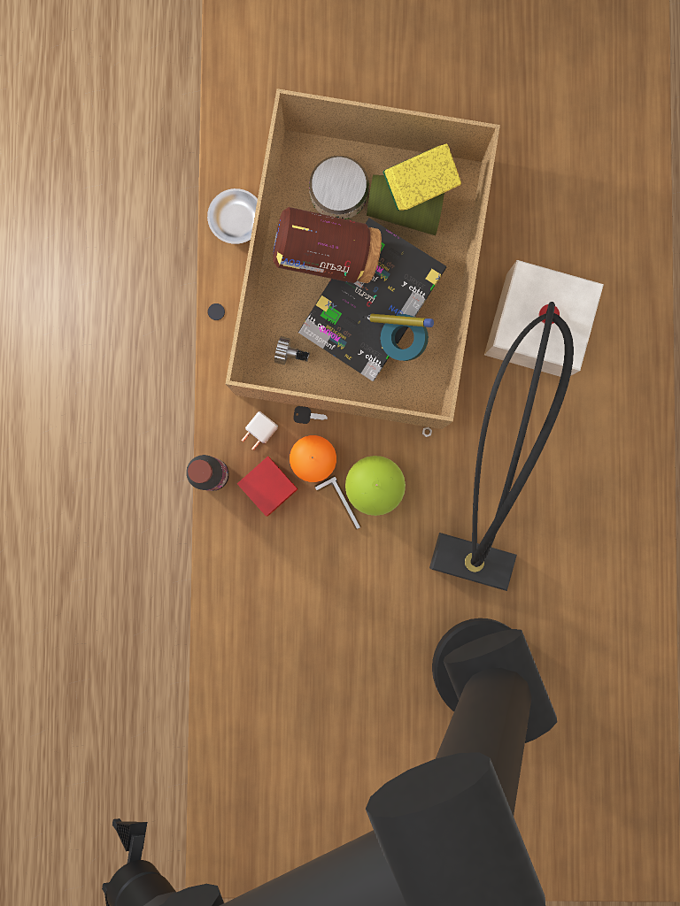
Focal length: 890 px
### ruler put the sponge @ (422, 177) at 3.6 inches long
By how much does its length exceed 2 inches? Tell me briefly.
That comes to 1.6 inches.

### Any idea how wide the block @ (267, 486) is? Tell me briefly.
2.3 inches wide.

